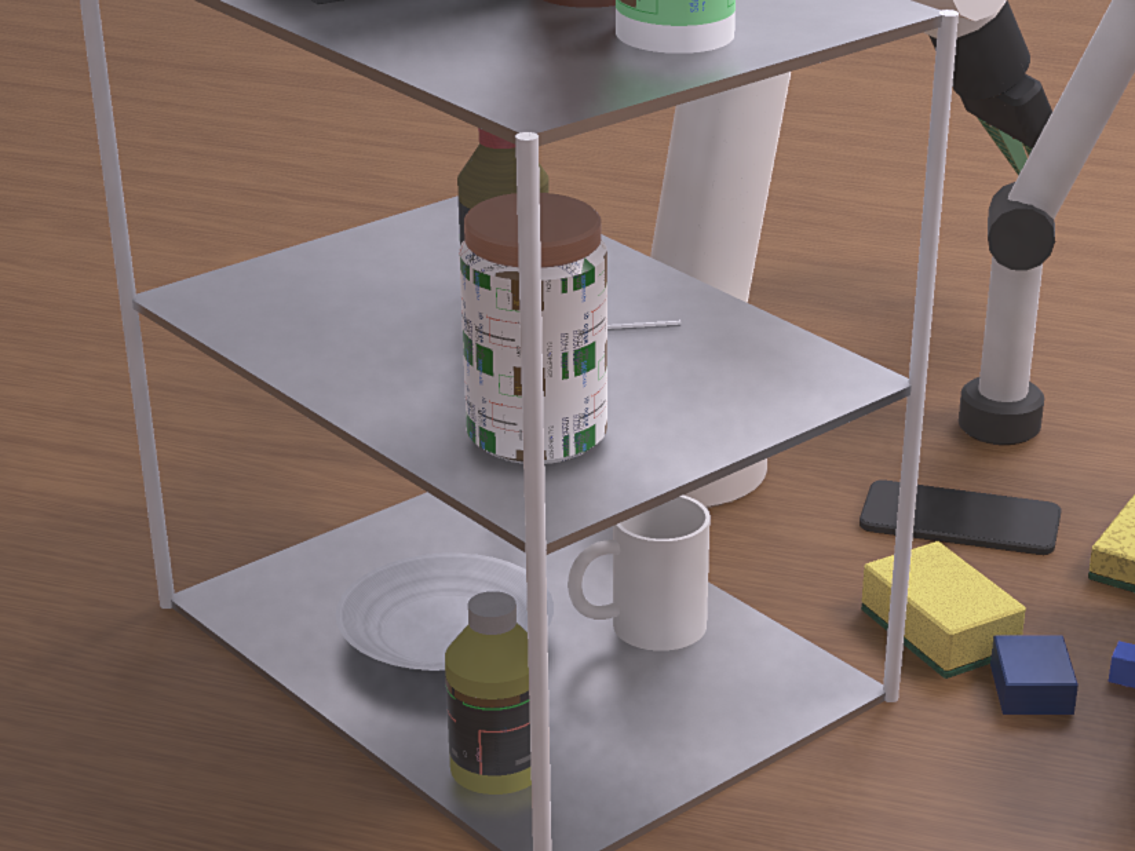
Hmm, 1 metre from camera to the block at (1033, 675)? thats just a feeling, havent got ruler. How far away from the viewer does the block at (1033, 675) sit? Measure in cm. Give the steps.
Real size ~ 5.6 cm
Endpoints: (993, 674), (1075, 674)
Apparent size = 1075 - 993 = 82 px
Focal length ~ 2190 px
Distance = focal length * real size / apparent size = 2190 * 5.6 / 82 = 149.6 cm
